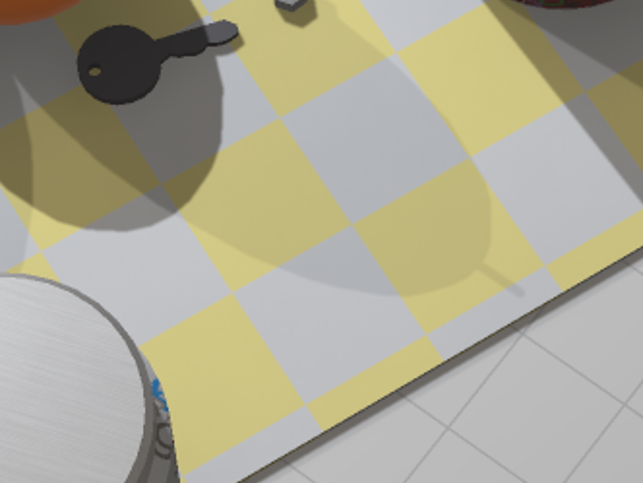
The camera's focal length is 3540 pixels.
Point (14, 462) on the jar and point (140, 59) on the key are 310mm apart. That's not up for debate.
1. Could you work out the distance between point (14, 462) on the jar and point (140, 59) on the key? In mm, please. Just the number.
310
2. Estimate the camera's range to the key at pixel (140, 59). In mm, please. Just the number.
1395
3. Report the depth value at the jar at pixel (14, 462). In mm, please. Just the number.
1120
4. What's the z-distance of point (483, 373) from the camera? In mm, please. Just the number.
1348
